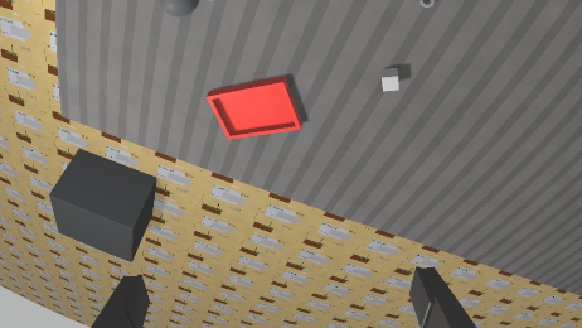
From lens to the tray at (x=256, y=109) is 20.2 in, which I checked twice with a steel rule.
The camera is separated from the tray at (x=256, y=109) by 20.2 in.
